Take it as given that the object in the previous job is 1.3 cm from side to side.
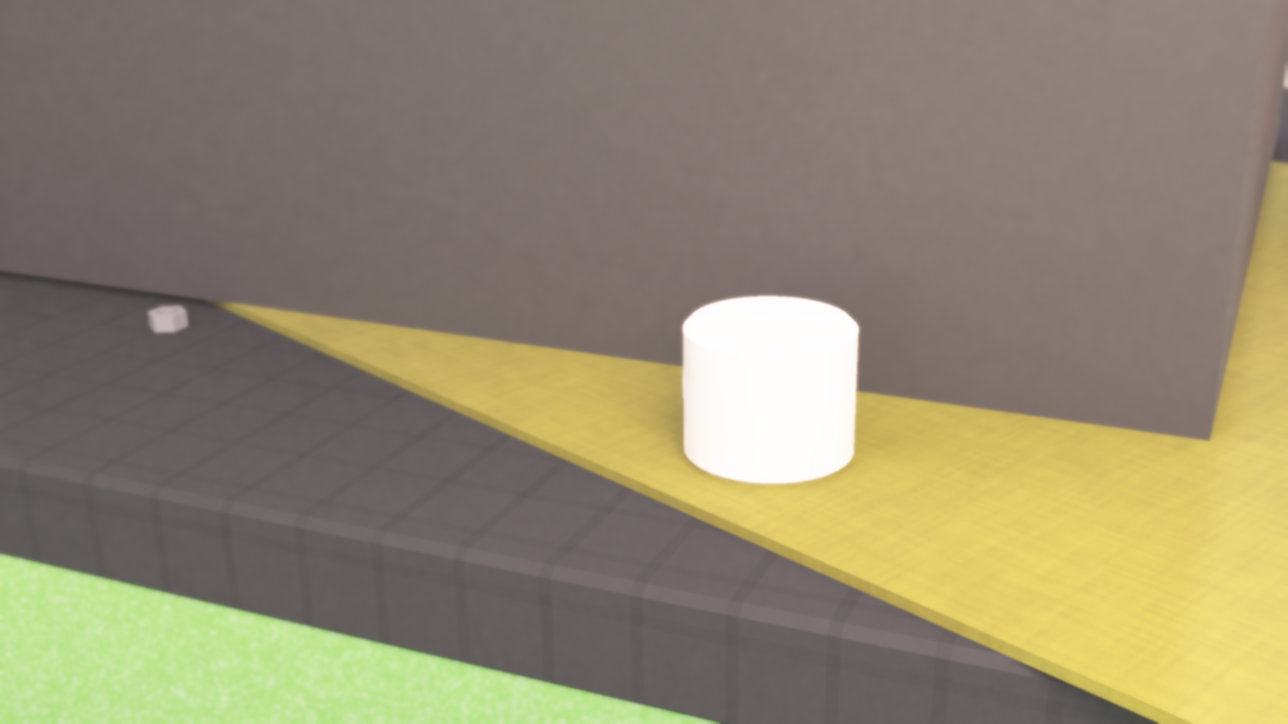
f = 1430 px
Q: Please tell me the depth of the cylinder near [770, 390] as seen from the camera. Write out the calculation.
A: True span ~ 3.7 cm
Edge pixels: (684, 391), (854, 391)
Span in the image = 854 - 684 = 170 px
Depth = focal length * true span / span in the image = 1430 * 3.7 / 170 = 31.1 cm
